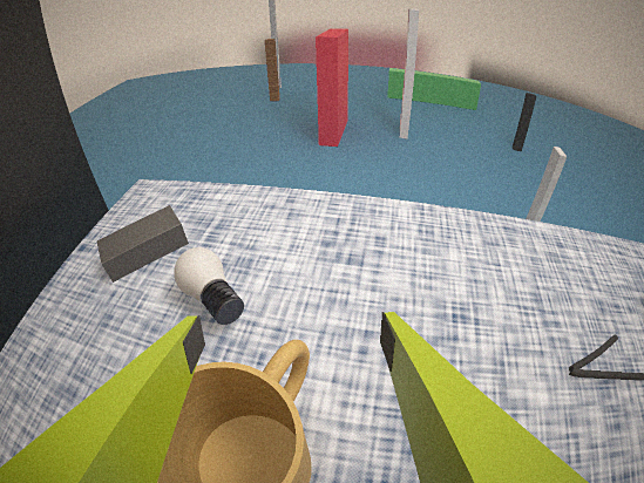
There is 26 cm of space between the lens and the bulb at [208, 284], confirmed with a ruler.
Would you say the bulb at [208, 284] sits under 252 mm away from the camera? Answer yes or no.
no

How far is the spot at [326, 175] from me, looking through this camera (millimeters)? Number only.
2051

